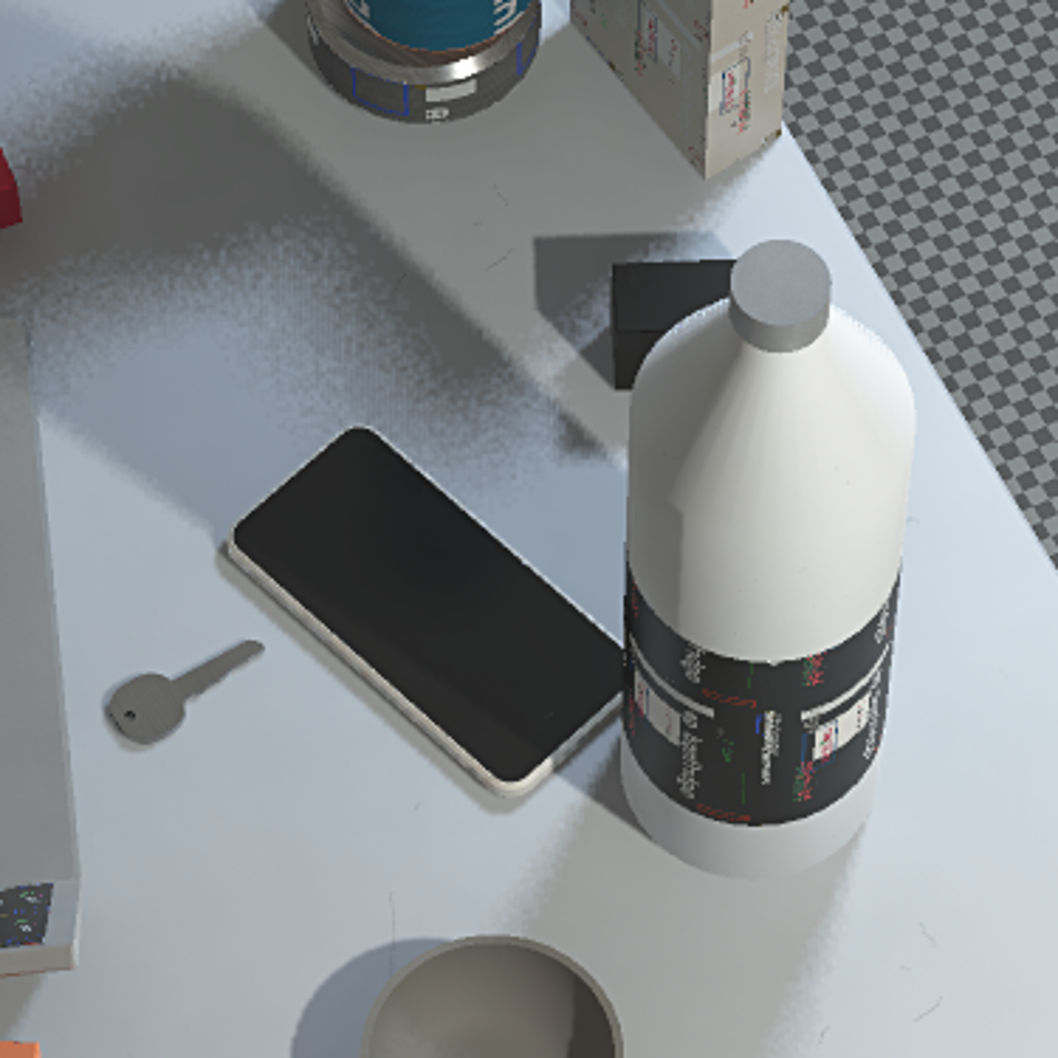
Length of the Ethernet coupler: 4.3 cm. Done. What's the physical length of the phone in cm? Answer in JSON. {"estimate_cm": 14}
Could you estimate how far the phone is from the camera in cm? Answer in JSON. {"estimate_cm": 210}
